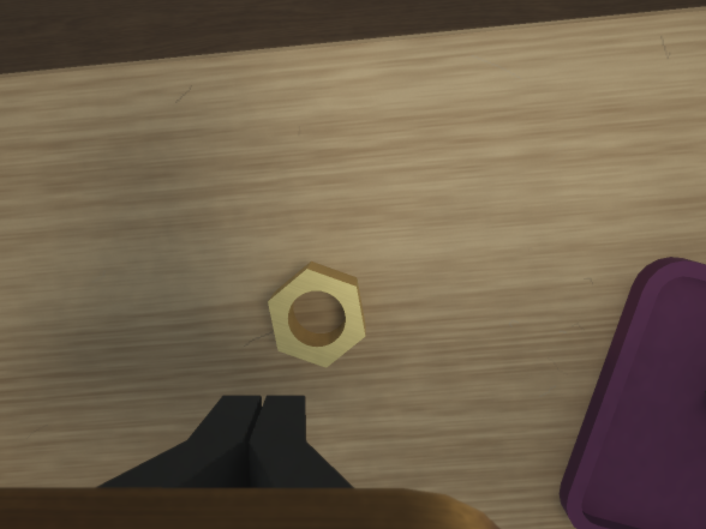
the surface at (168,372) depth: 29cm
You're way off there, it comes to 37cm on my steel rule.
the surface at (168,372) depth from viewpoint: 37cm
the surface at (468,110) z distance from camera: 34cm
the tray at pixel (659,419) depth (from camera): 36cm
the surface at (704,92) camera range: 34cm
